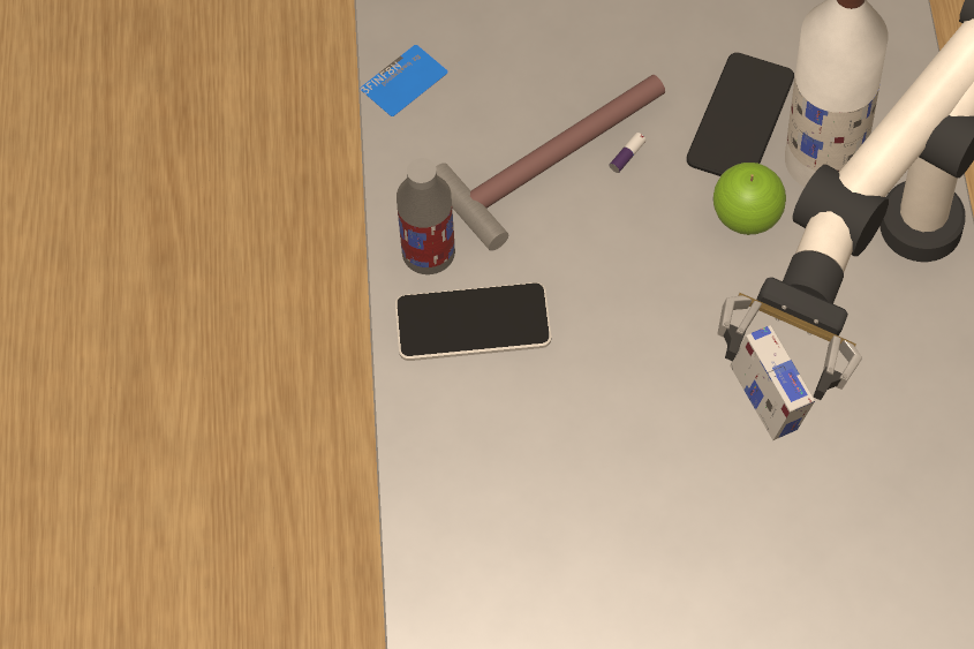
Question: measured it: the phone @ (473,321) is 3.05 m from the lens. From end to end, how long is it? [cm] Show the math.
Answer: Distance = 305.0 cm (as stated)
Opposite edges: (398, 328), (548, 314)
Size in pixels = sqrt((548 - 398)**2 + (328 - 314)**2) = 151 px
Focal length ~ 2540 px
Physical size = distance * size in pixels / focal length = 305.0 * 151 / 2540 = 18.1 cm
